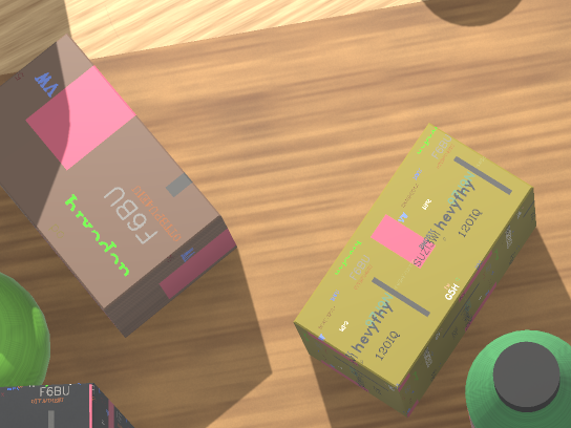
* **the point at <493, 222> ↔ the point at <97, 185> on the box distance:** 0.2 m
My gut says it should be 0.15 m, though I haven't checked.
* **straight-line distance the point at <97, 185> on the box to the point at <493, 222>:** 0.2 m
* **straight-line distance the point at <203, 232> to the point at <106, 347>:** 0.09 m
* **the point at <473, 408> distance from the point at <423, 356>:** 0.05 m
